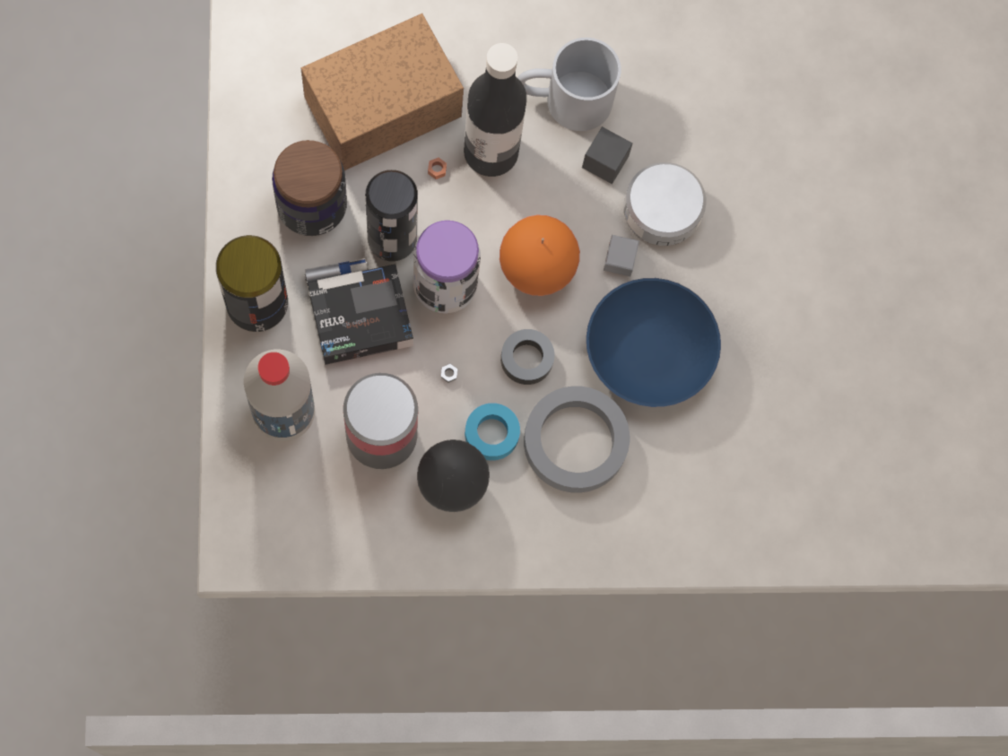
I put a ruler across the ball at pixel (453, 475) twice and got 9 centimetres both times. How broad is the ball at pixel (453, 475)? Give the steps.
Real span = 9.0 cm (as stated)
There's nothing to calculate: the width is 9.0 cm.
